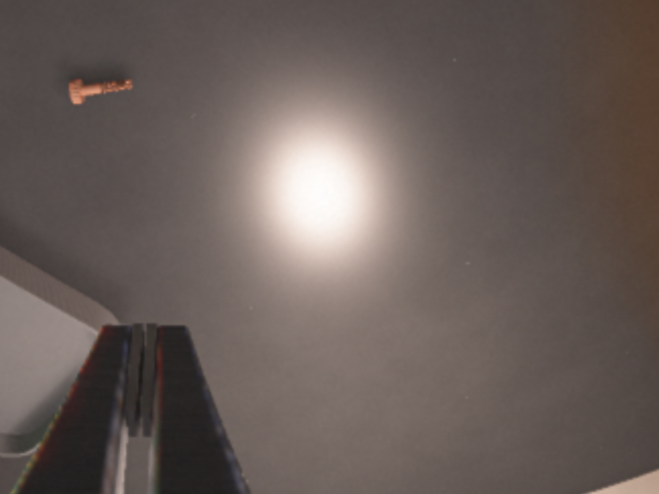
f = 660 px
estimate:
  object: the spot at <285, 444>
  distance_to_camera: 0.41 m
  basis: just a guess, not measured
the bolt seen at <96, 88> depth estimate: 0.36 m
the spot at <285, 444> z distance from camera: 0.61 m
